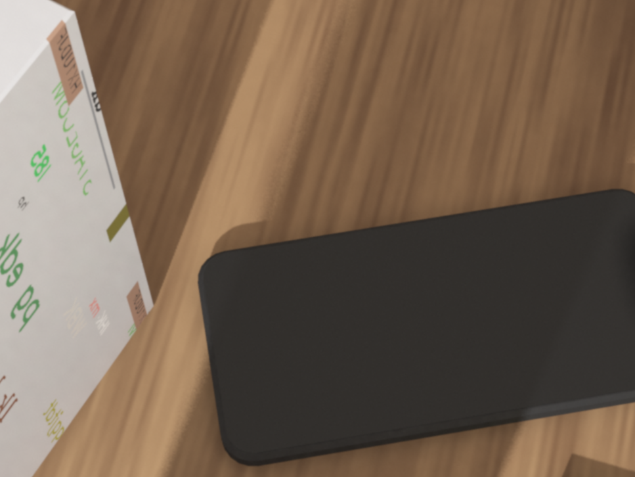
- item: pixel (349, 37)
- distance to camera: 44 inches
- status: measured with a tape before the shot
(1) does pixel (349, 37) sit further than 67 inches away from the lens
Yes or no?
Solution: no
